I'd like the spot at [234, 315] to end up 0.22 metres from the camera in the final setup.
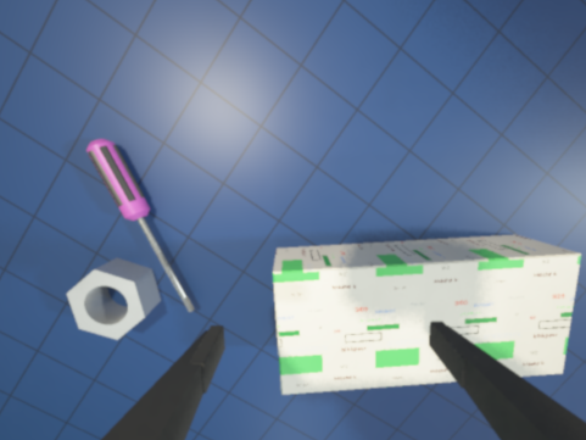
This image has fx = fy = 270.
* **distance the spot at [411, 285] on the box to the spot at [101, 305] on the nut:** 0.18 metres
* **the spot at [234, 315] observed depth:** 0.18 metres
